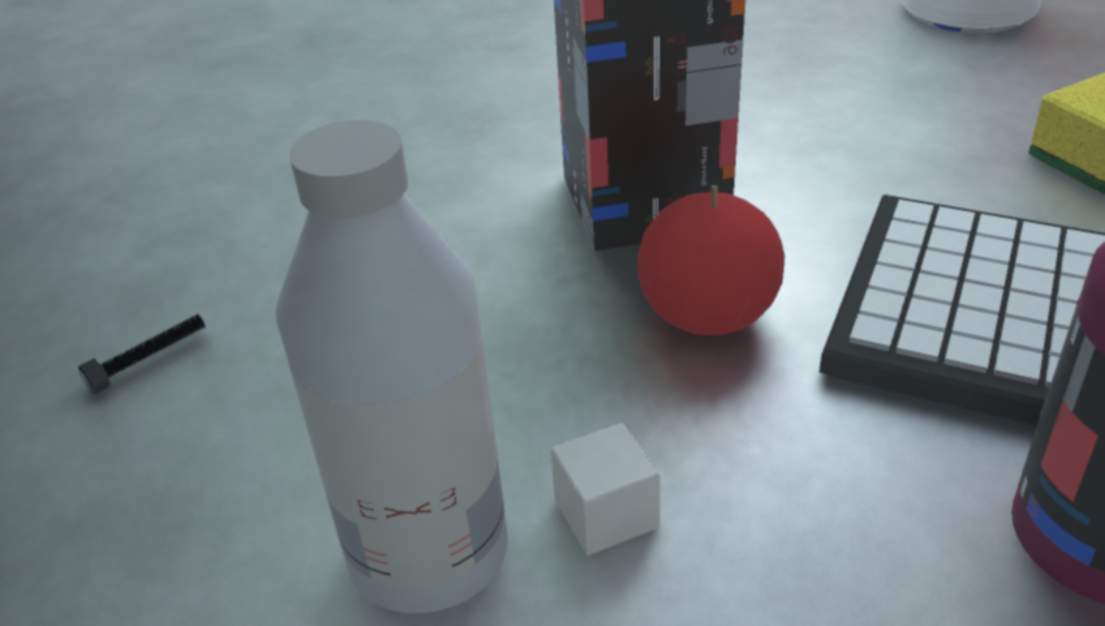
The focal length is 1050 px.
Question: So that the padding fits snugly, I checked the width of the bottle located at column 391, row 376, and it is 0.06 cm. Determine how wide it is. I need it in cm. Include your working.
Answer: 0.06 cm can't be right, so I'll go by the picture.
Distance: about 31.2 cm
Edge pixels: (294, 379), (483, 352)
Size in pixels = sqrt((483 - 294)^2 + (379 - 352)^2) = 191 px
Real size = distance * size in pixels / focal length = 31.2 * 191 / 1050 = 5.7 cm
